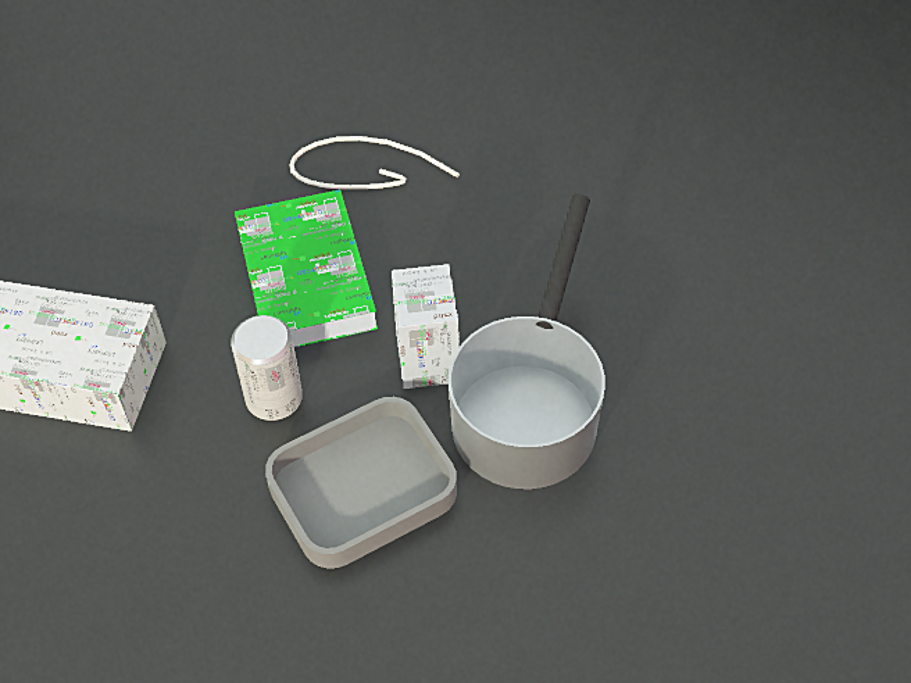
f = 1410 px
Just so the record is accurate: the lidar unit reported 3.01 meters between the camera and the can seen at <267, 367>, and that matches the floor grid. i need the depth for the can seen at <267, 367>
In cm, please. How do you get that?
Depth = 301.0 cm (as stated)
No estimate is needed, so the answer is 301.0 cm.
